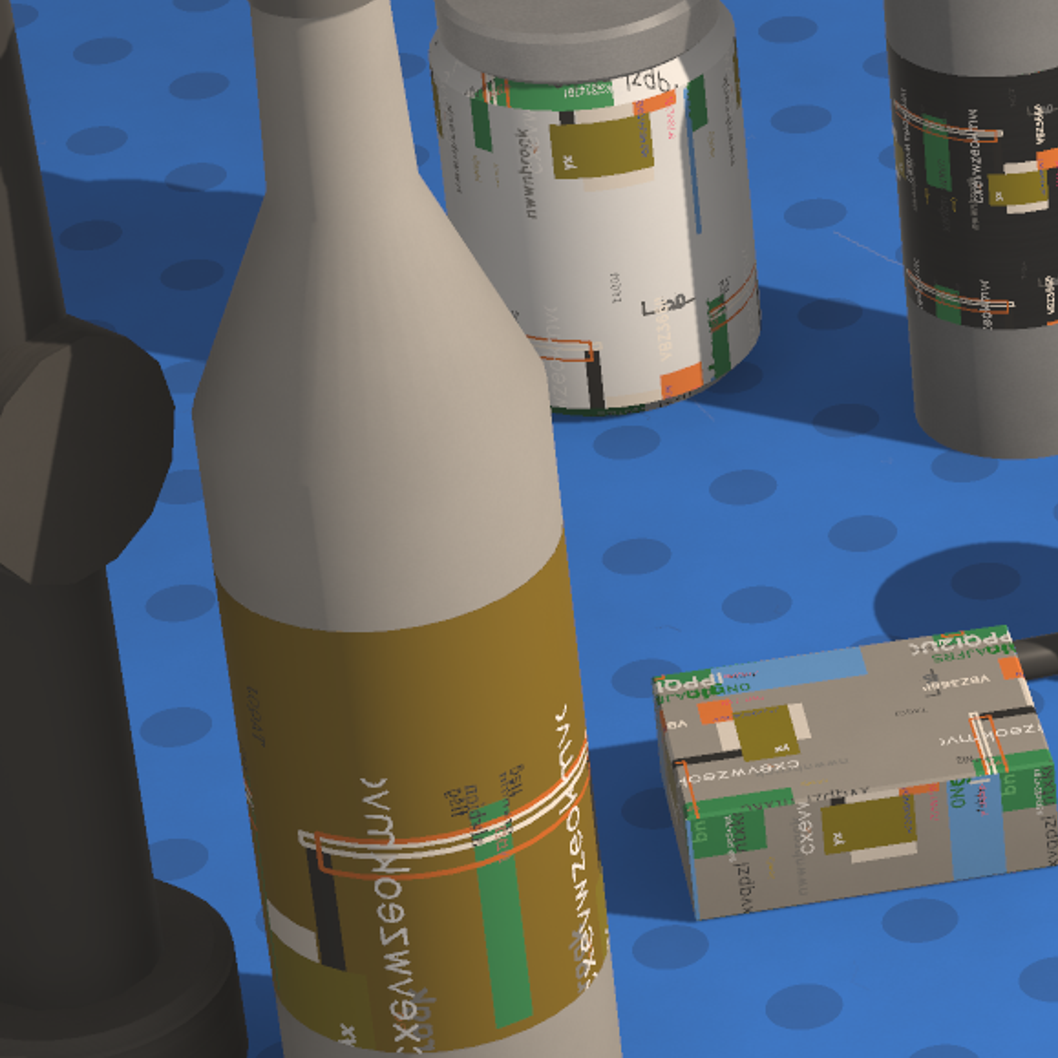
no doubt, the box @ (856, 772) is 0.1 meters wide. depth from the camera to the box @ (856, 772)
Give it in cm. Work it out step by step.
Physical size ≈ 10.0 cm (given)
Edge pixels: (667, 800), (1046, 741)
Size in pixels = sqrt((1046 - 667)^2 + (800 - 741)^2) = 384 px
Focal length ≈ 6190 px
Depth = focal length * physical size / size in pixels = 6190 * 10.0 / 384 = 161.2 cm
